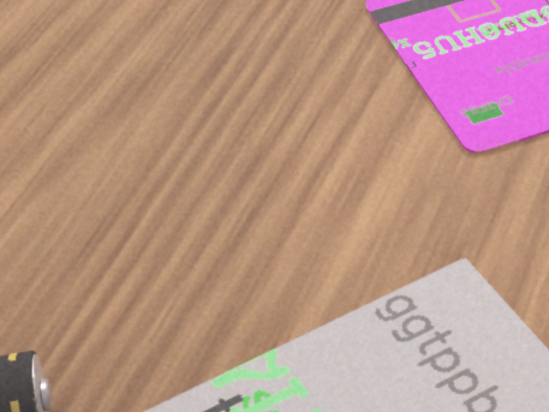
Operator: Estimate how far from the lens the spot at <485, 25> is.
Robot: 294 mm
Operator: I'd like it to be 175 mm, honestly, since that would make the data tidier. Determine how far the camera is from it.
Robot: 294 mm
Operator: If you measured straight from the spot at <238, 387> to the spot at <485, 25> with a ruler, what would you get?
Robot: 125 mm
